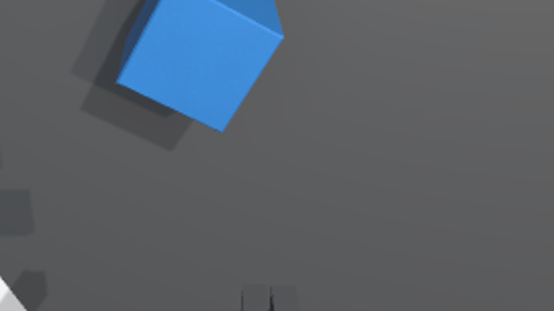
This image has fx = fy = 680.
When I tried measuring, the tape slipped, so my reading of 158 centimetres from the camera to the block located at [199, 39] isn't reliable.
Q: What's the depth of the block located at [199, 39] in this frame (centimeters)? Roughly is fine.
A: The camera is 20 centimetres from the block located at [199, 39].
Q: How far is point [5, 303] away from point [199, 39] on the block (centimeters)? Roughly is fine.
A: I'd say 17 centimetres.
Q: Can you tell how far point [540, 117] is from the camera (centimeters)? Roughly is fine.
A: Estimated at 28 centimetres.
